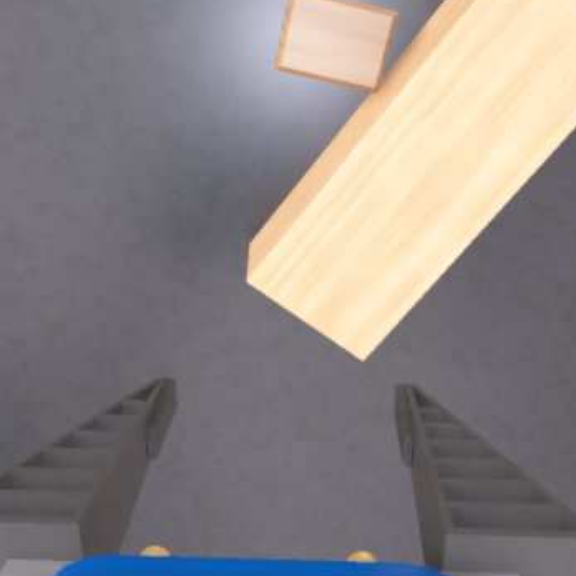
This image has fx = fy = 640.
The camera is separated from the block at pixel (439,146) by 173 millimetres.
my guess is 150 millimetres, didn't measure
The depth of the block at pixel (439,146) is 173 millimetres.
